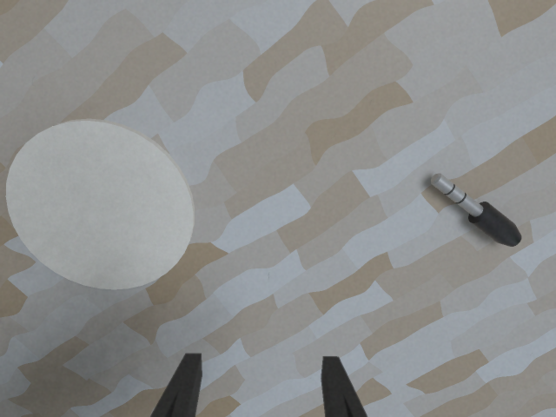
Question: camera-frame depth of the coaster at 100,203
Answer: Around 0.215 m.

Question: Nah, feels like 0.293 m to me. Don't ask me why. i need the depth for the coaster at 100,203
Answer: It's about 0.215 m away.

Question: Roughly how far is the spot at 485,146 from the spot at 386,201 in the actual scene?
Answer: They're about 0.052 m apart.

